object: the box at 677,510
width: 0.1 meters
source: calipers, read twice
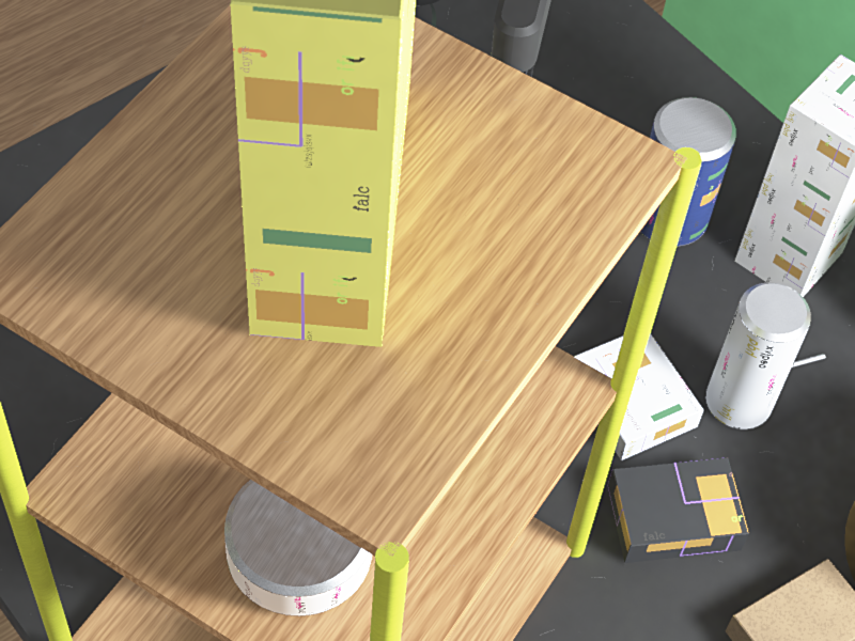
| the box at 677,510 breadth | 0.1 meters |
